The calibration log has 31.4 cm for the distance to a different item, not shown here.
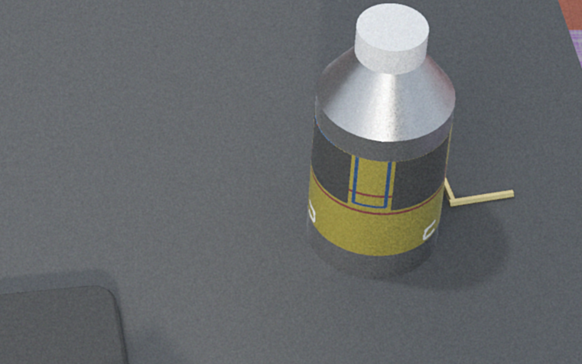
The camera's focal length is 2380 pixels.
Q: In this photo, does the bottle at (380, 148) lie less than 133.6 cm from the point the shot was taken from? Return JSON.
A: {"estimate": true}
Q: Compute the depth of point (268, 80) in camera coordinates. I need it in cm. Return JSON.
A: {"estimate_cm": 114.7}
